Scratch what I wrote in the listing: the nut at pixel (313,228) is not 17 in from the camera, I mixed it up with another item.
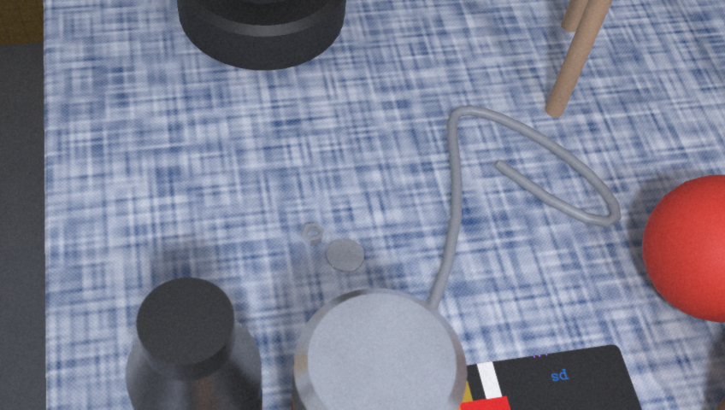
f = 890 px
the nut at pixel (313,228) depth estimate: 18 in
